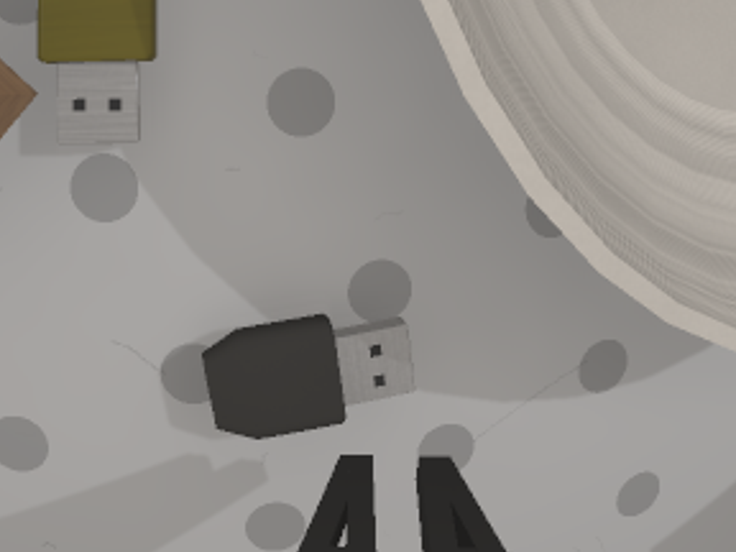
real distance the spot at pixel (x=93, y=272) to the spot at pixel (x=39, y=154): 20 millimeters
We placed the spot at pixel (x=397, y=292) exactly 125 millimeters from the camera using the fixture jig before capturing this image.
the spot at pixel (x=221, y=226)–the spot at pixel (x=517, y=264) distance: 51 millimeters
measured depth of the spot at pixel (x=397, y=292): 125 millimeters
